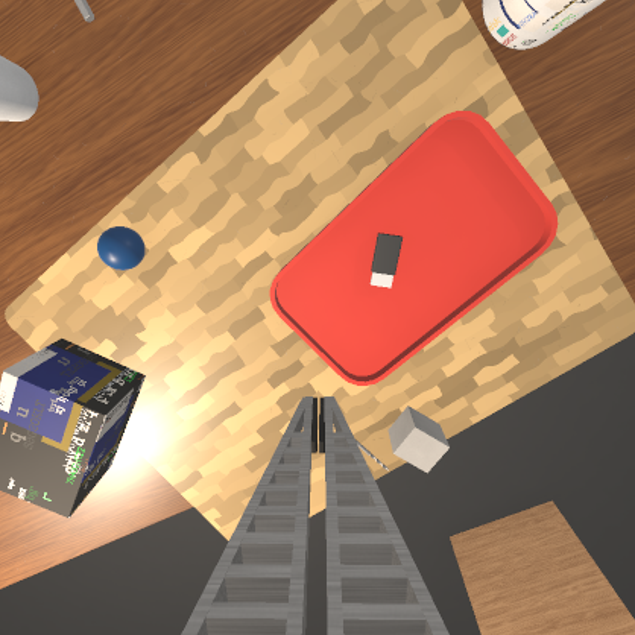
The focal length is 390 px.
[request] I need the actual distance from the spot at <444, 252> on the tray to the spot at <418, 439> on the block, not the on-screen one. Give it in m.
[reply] 0.195
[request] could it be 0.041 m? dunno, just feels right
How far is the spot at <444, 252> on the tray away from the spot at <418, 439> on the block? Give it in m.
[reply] 0.195
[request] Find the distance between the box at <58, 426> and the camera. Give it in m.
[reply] 0.376
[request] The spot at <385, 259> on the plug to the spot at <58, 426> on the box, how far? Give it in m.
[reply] 0.357
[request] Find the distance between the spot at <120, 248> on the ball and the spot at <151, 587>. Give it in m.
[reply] 1.983
